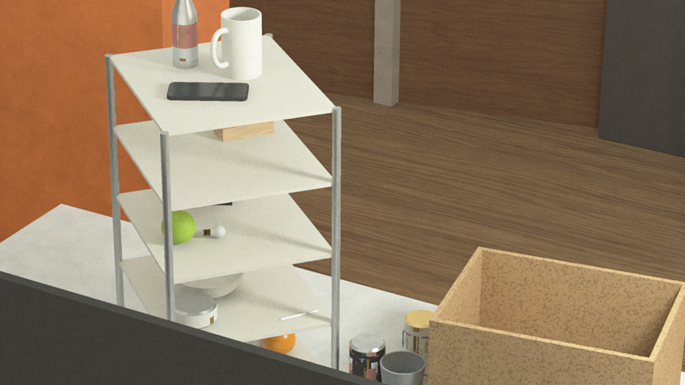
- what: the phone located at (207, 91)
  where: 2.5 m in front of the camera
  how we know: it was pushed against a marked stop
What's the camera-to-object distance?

2.5 m

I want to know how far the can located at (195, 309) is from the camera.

2.58 m

